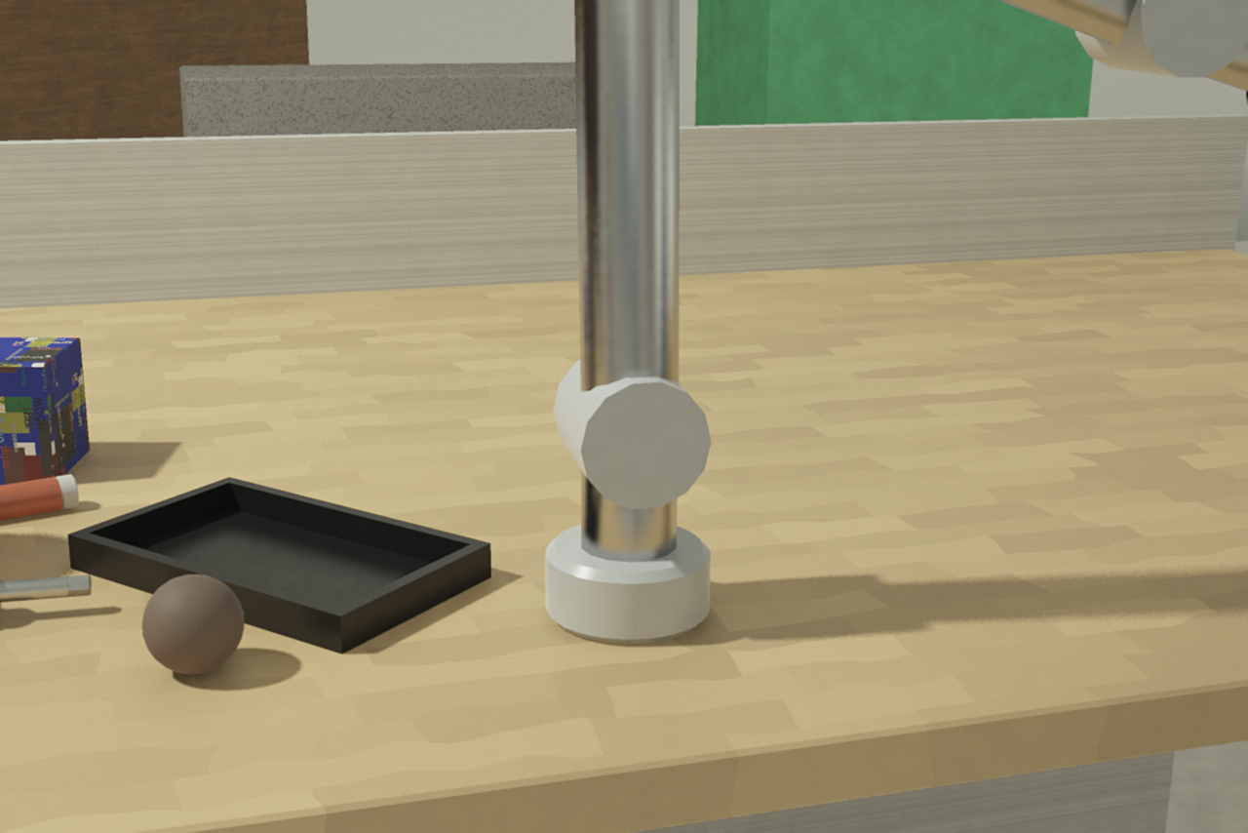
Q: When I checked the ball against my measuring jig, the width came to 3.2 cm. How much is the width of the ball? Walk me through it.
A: Real size ~ 3.2 cm (from the question)
There's nothing to calculate: the width is 3.2 cm.
